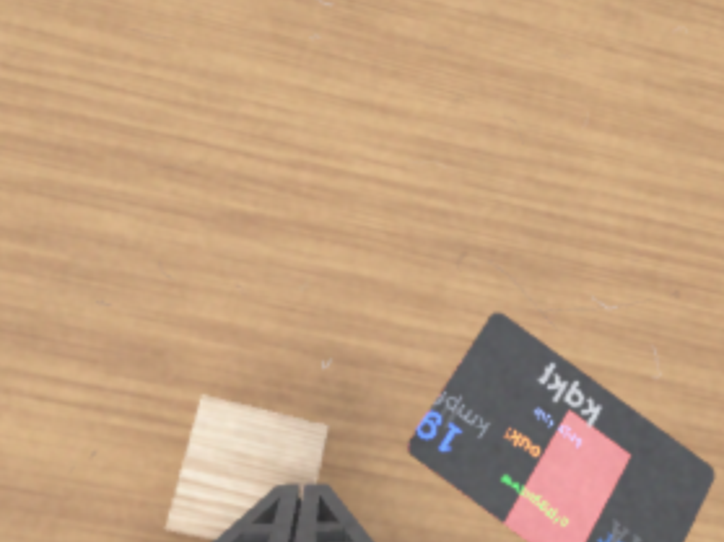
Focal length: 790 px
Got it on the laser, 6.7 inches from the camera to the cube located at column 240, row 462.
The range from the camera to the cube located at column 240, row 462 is 6.7 inches.
